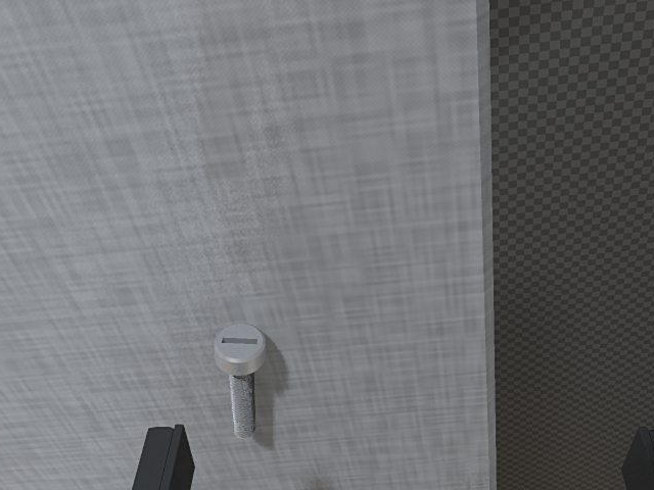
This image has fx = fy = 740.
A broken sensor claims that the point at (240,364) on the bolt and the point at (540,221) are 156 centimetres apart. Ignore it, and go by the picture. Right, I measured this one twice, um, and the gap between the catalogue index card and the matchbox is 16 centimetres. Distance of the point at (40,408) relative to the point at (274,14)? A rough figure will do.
approx. 11 centimetres

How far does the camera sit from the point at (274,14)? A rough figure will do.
approx. 10 centimetres

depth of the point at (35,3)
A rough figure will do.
approx. 10 centimetres

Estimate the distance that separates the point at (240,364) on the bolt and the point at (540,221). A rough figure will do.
approx. 114 centimetres

